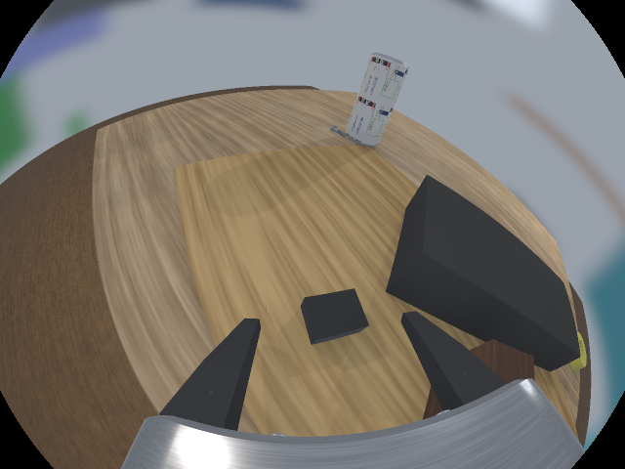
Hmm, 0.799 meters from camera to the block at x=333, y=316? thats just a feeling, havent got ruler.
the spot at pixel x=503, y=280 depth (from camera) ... 0.104 meters
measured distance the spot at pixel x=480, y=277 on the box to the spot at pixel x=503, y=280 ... 0.029 meters
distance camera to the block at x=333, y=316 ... 0.104 meters
